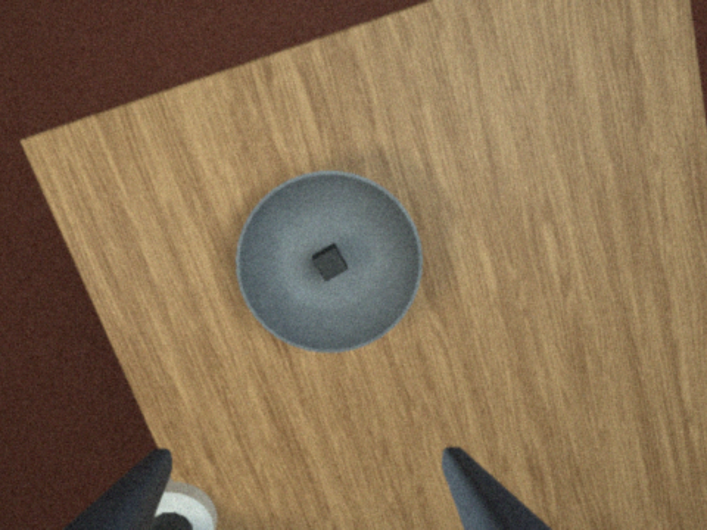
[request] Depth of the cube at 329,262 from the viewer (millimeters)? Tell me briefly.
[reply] Depth: 427 millimeters.
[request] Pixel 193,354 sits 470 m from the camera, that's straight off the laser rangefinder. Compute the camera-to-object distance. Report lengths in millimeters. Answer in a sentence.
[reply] Roughly 467 millimeters. The 470 m figure must have the wrong number or unit.
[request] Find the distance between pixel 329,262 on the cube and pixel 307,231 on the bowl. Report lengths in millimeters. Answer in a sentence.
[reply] It's about 40 millimeters.
